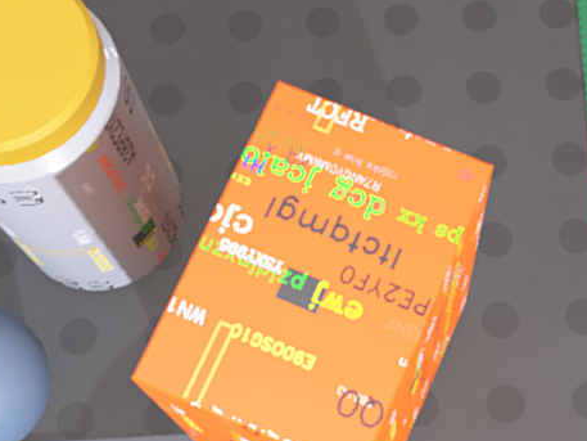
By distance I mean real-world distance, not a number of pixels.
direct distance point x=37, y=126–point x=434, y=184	11.6 cm
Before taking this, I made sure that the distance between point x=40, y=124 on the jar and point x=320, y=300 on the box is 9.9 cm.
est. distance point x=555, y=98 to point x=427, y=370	15.2 cm
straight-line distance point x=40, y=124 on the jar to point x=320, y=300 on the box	9.9 cm
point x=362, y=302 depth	34.5 cm
